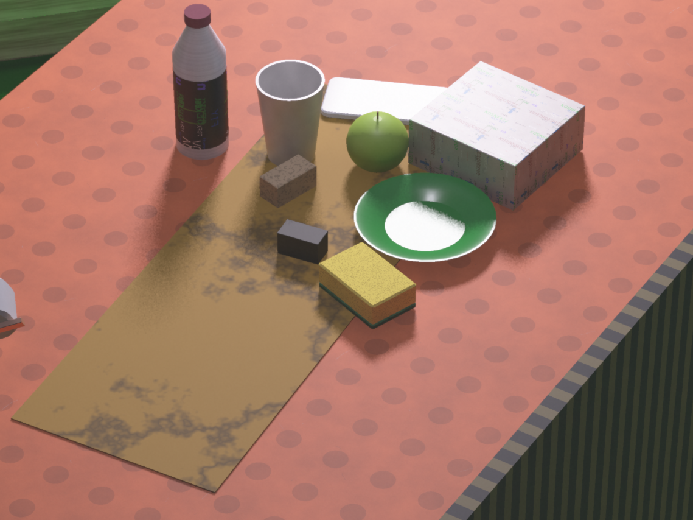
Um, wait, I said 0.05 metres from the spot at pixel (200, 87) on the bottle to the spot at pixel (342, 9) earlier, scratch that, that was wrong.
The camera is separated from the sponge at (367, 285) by 3.35 metres.
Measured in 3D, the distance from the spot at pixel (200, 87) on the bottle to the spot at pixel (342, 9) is 0.36 metres.
